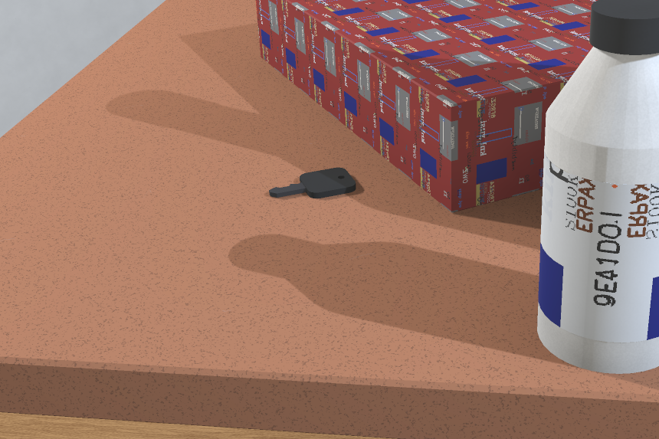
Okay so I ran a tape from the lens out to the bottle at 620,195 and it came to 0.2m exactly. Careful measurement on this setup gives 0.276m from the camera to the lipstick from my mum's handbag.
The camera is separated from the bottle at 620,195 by 0.2m.
